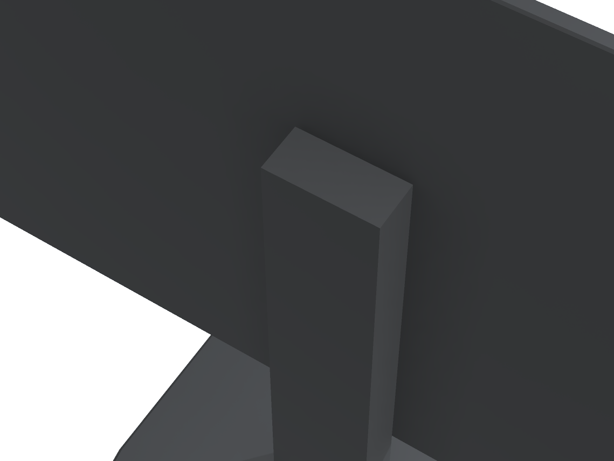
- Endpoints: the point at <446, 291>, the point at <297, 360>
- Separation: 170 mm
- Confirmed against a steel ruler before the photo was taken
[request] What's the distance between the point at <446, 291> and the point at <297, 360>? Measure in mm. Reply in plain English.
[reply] 170 mm
